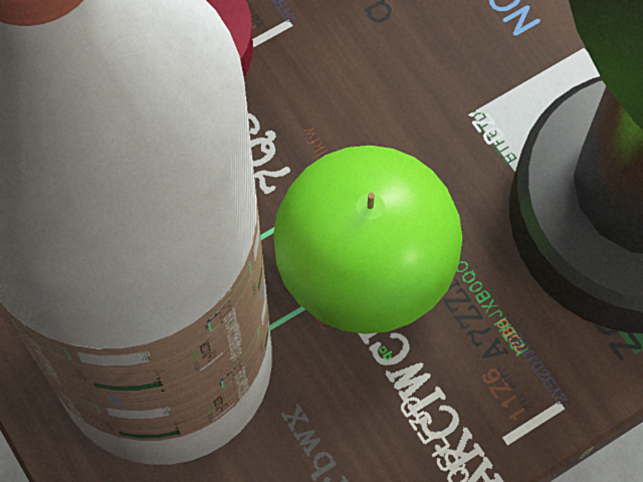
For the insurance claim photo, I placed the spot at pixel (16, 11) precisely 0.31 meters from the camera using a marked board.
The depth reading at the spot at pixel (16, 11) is 0.31 meters.
